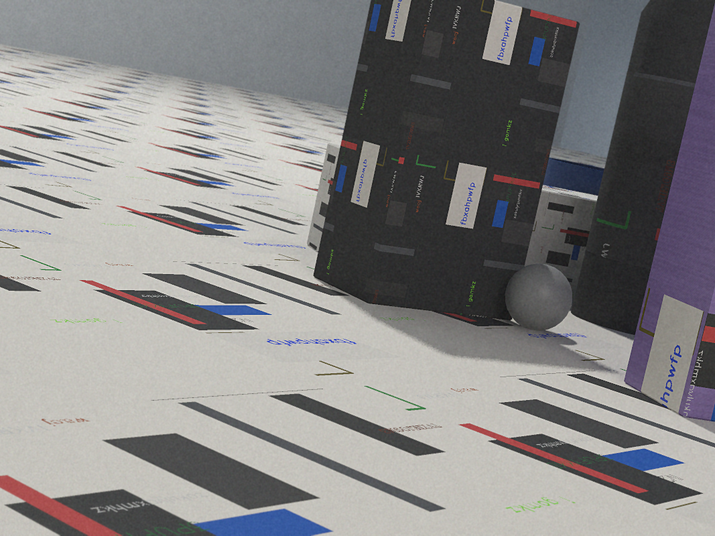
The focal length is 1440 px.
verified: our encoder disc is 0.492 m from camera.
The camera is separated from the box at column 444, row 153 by 0.752 m.
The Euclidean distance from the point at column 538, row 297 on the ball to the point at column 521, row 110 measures 0.101 m.
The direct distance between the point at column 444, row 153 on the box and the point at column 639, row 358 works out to 0.158 m.
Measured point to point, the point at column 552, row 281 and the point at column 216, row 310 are 0.208 m apart.
